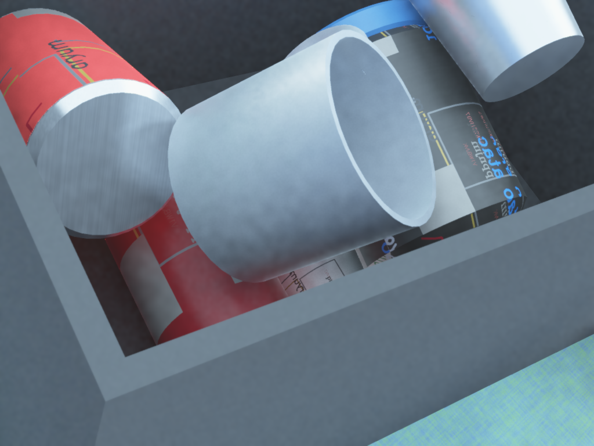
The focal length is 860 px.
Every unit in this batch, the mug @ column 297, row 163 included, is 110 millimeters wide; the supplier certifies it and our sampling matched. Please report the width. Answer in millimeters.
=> 110 millimeters
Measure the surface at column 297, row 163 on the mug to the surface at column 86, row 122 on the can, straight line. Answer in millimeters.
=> 123 millimeters
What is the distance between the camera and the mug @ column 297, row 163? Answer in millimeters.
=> 435 millimeters
